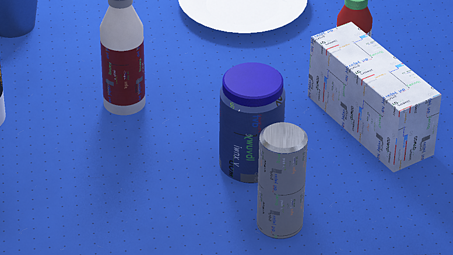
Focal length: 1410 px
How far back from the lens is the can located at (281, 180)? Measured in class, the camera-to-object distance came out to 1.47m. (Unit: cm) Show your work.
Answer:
Distance from the camera = 147.0 cm, as given
There's nothing to calculate: the depth is 147.0 cm.
